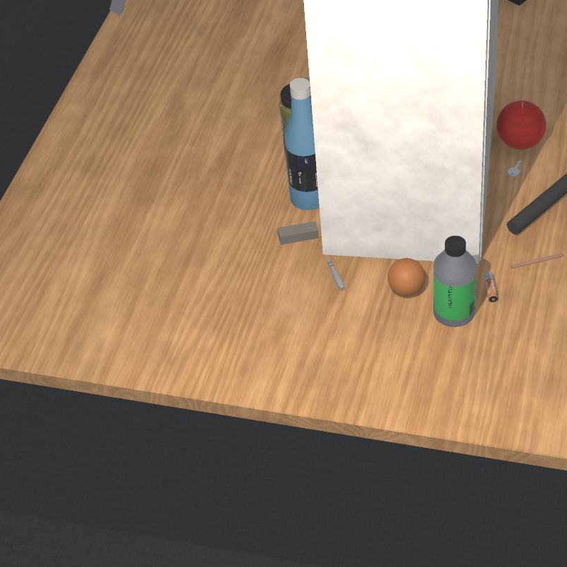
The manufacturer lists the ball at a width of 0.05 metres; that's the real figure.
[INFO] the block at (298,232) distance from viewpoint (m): 2.09
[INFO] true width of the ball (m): 0.05
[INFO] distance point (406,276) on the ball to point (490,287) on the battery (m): 0.12
